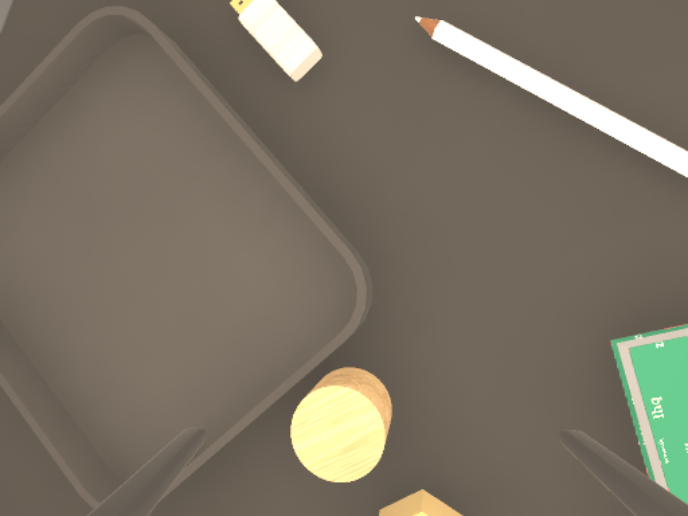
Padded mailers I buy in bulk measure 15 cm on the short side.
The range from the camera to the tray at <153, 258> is 24 cm.
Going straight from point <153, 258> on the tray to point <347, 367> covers 10.9 cm.
